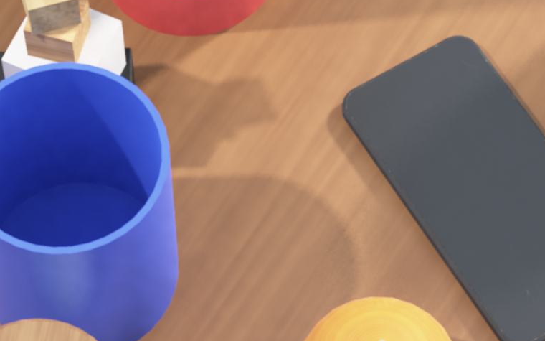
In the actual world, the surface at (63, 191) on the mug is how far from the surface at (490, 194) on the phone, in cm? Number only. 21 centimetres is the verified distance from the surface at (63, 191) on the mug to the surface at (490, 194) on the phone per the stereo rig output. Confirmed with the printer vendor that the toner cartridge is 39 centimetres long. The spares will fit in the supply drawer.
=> 21
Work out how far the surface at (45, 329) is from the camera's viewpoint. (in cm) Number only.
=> 112
